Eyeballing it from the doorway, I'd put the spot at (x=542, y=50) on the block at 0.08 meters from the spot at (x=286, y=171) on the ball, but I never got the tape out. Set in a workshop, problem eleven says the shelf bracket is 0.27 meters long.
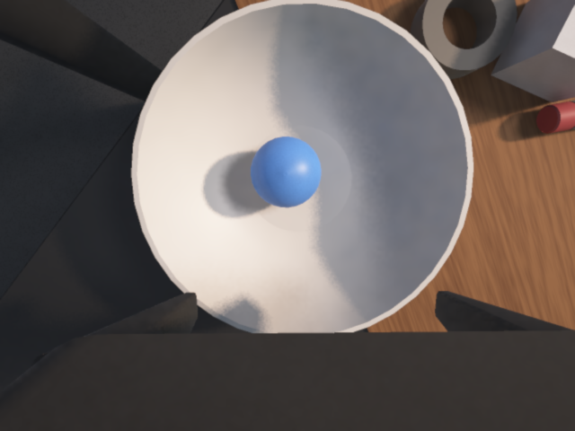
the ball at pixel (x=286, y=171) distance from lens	0.16 meters.
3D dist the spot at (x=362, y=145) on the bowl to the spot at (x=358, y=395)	0.18 meters.
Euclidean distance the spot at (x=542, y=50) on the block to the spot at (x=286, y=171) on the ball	0.15 meters.
